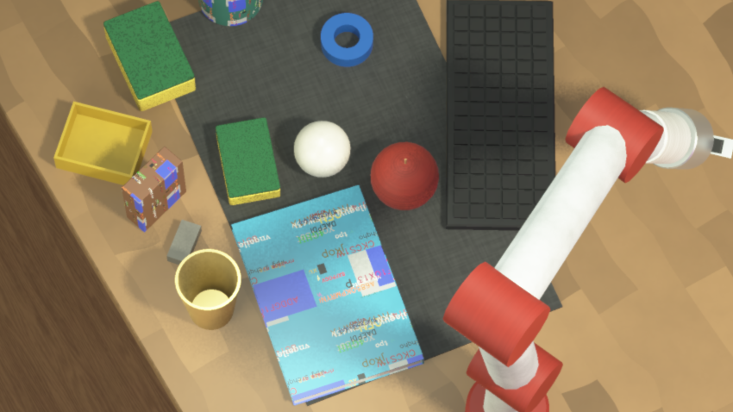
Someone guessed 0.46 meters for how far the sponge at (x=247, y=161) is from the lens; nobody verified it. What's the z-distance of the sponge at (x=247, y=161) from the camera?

Somewhere near 3.15 meters.

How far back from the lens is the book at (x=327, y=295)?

Depth: 3.09 meters.

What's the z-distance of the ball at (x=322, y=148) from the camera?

Around 3.11 meters.

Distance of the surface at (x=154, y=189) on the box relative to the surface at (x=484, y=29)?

It comes to 0.46 meters.

